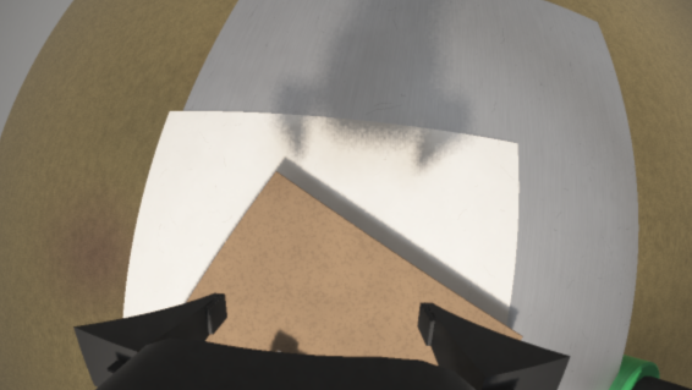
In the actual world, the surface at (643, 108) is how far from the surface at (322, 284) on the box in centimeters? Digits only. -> 214
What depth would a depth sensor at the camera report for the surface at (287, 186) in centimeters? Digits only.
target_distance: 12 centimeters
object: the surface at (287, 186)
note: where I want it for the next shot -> 24
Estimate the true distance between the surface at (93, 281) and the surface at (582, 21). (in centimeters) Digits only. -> 211
